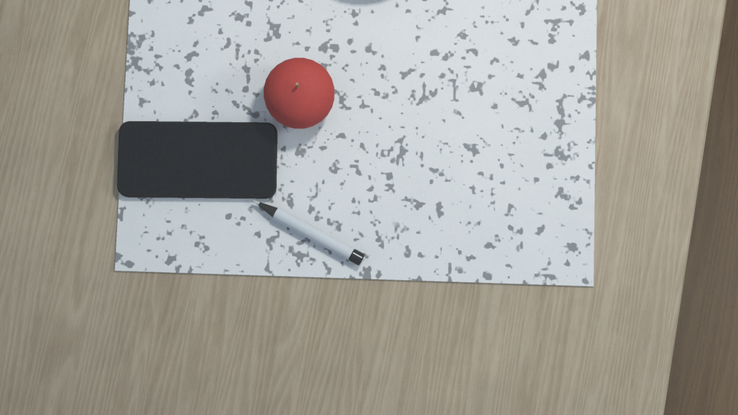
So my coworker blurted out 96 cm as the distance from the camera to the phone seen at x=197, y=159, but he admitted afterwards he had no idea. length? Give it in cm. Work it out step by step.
Distance ≈ 125.2 cm
Opposite edges: (118, 159), (277, 160)
Span in the image = √((277 − 118)² + (160 − 159)²) = 159 px
Focal length ≈ 1350 px
Actual span = distance × span in the image ÷ focal length = 125.2 × 159 ÷ 1350 = 14.7 cm
